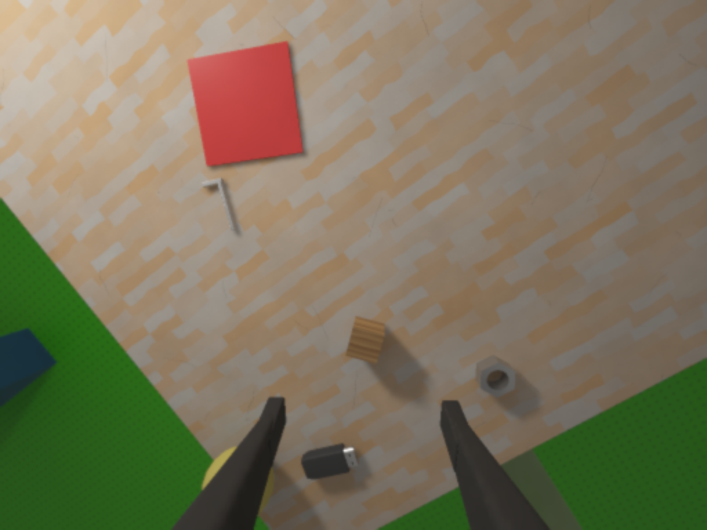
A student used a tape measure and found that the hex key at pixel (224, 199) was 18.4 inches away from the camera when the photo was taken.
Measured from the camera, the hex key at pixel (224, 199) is 18.4 inches away.
